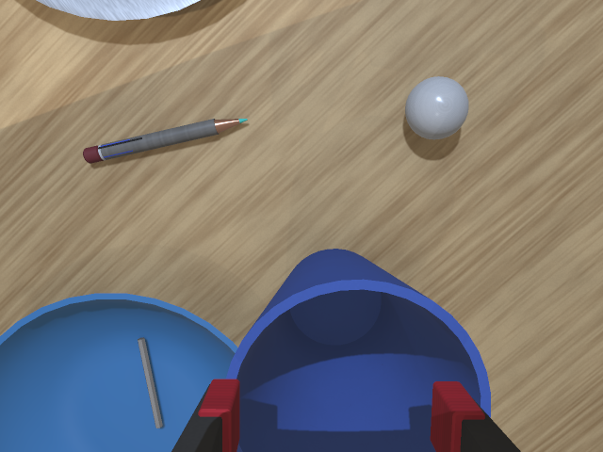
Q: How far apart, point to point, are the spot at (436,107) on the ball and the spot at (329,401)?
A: 13.9 cm
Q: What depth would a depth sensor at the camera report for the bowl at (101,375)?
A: 24.8 cm
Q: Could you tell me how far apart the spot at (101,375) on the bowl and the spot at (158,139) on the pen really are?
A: 13.4 cm
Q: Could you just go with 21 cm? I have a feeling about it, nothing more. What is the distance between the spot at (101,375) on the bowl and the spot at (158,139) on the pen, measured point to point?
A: 13.4 cm
